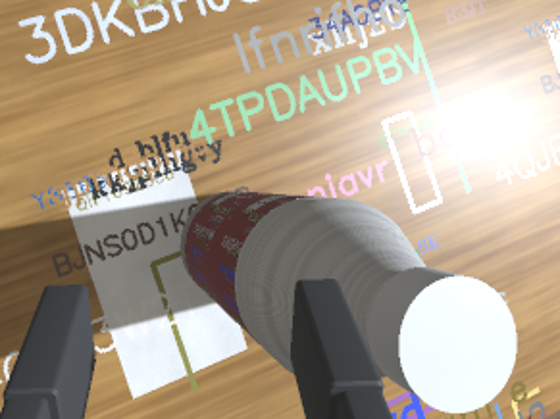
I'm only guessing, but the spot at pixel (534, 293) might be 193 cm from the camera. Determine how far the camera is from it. 38 cm
